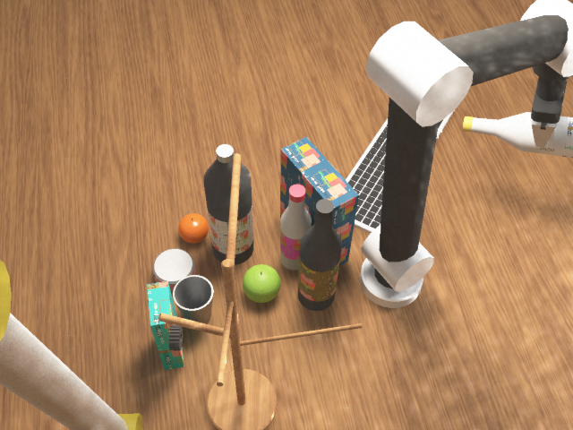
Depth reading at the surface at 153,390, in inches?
50.2 in.
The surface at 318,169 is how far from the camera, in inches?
50.9 in.
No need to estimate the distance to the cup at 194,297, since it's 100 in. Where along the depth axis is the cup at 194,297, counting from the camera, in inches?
100 in.
